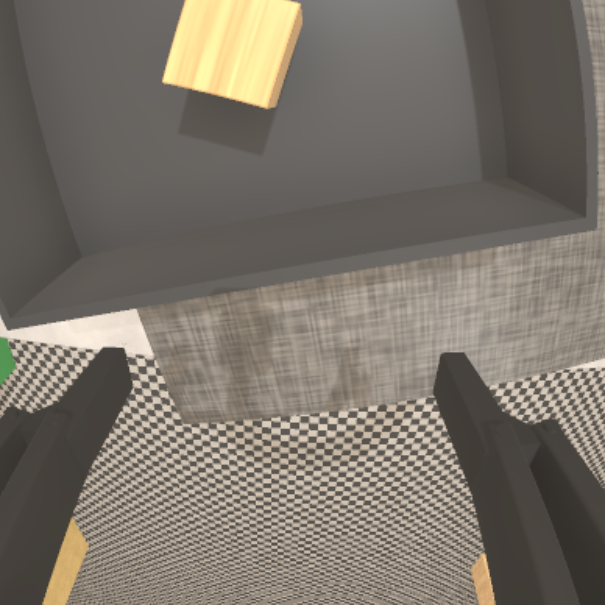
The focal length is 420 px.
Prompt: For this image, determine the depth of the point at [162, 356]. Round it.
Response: Depth: 30cm.

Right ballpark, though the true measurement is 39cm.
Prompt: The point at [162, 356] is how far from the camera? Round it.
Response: The camera is 39cm from the point at [162, 356].

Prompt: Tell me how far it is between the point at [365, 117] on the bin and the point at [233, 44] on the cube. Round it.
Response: Straight line: 12cm.

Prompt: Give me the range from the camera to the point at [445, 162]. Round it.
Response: 30cm from the camera.

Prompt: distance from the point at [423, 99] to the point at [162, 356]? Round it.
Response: 32cm

